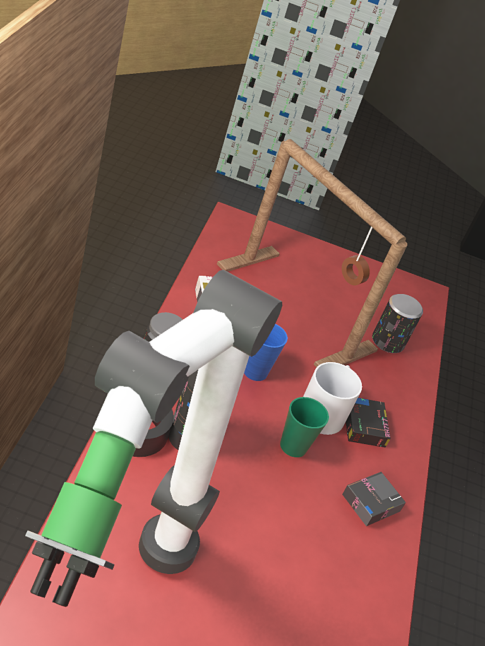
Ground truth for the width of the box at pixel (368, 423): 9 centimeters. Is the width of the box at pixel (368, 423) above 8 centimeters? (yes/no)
Yes
